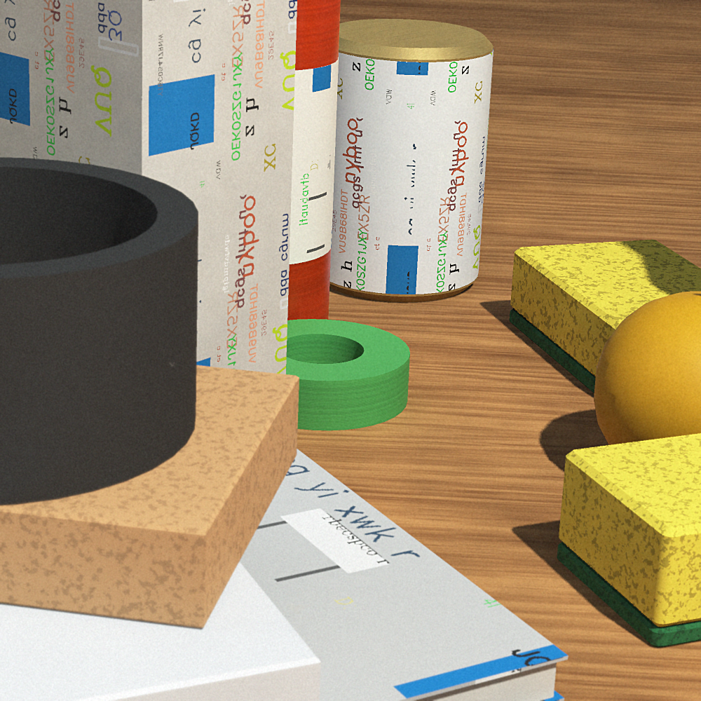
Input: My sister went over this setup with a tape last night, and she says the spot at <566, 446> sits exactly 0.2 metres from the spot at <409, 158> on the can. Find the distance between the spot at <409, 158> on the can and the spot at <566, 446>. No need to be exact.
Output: 0.2 metres
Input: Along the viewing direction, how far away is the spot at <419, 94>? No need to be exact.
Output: Roughly 0.9 metres
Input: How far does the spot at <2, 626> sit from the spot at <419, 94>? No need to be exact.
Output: Roughly 0.51 metres
